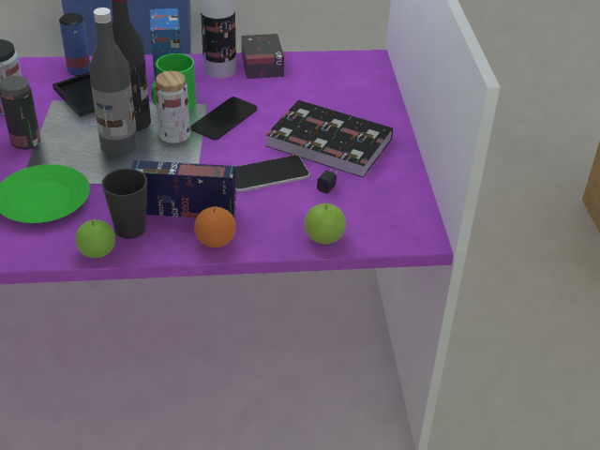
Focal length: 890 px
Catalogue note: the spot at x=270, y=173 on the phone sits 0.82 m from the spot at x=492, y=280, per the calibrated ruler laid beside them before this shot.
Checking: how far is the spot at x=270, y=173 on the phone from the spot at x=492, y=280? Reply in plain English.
I get 0.82 m.
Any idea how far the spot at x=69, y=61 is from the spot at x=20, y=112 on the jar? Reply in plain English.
0.27 m
